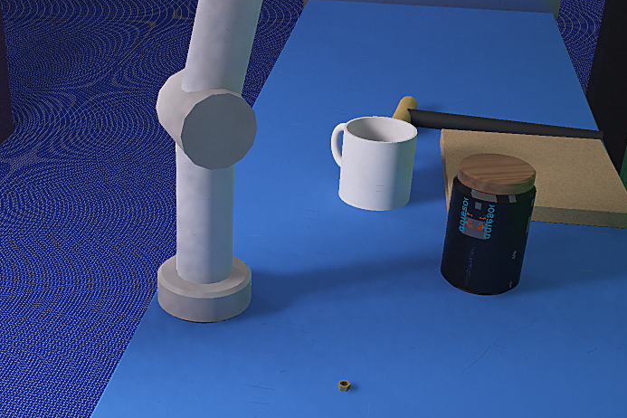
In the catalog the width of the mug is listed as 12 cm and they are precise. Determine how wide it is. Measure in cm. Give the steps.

Physical span ≈ 12.0 cm (your figure)
There's nothing to calculate: the width is 12.0 cm.
